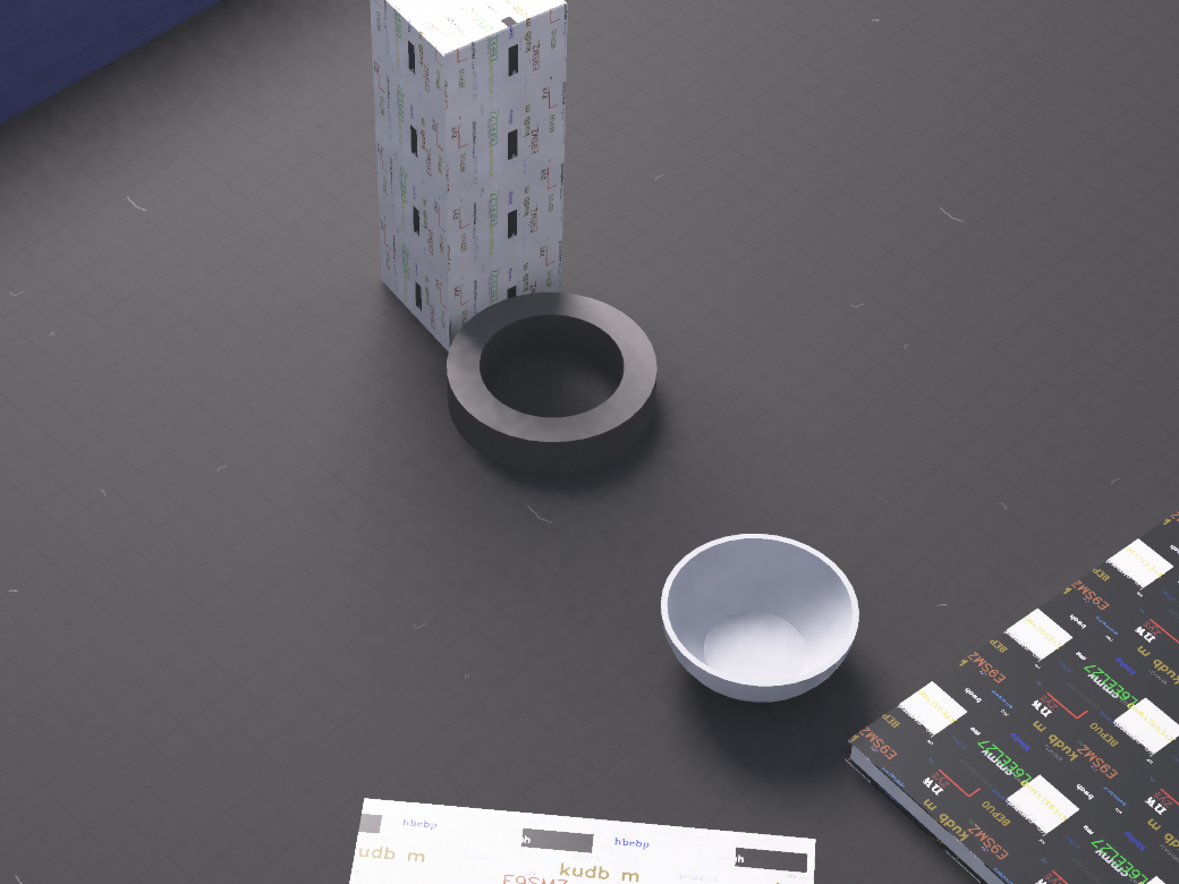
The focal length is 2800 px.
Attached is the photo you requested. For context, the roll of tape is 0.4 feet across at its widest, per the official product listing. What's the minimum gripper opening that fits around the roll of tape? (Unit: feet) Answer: 0.4 feet.
